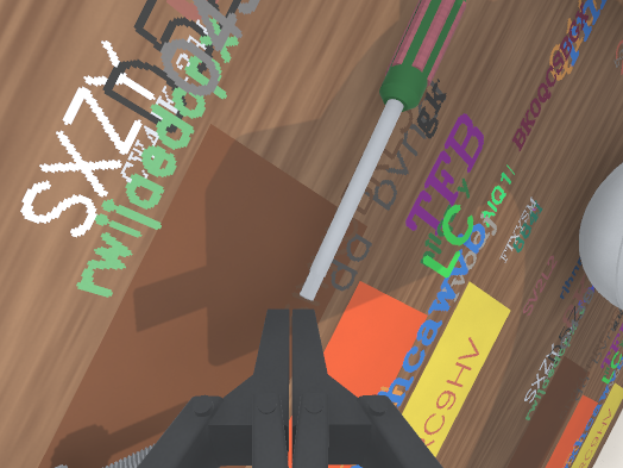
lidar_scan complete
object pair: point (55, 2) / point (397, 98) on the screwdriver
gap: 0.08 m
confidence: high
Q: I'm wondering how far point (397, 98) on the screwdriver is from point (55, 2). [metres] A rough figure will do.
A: The 3D distance between point (397, 98) on the screwdriver and point (55, 2) comes to 0.08 m.
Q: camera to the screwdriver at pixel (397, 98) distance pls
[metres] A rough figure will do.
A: Relative to the camera, the screwdriver at pixel (397, 98) sits at a depth of 0.09 m.
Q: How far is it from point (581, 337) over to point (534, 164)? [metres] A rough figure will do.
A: The straight-line distance between point (581, 337) and point (534, 164) is 0.15 m.
